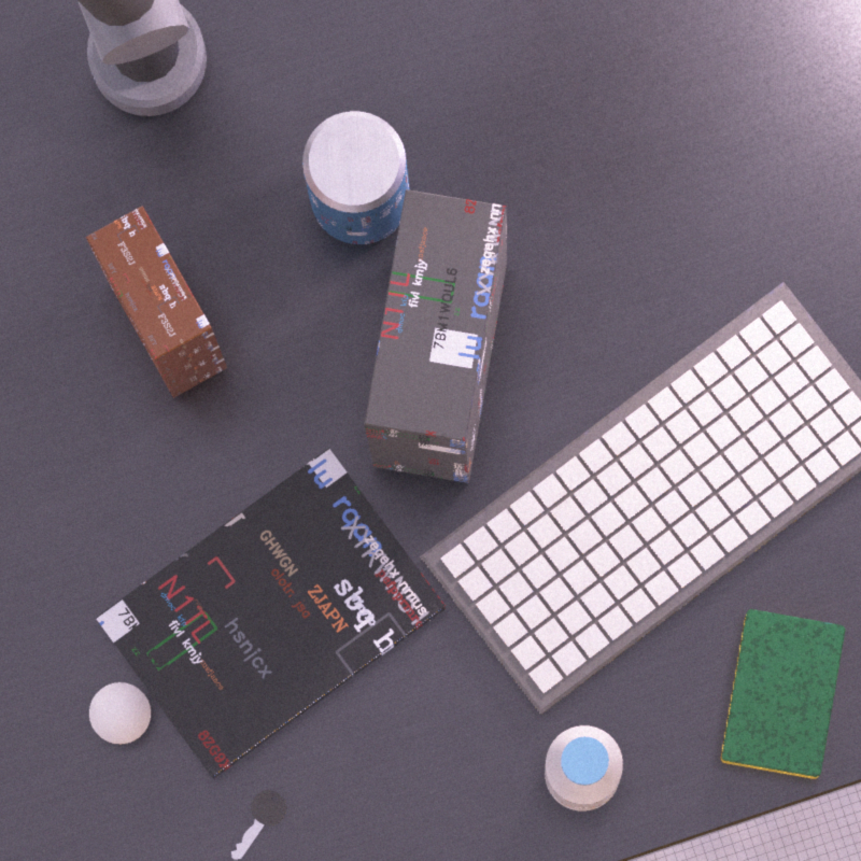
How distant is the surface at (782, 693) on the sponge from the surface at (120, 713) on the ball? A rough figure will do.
0.4m

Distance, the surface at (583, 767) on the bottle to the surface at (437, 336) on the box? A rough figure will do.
0.3m

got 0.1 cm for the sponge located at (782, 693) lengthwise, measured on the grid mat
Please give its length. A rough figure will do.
Roughly 0.1m. The 0.1 cm figure must have the wrong number or unit.

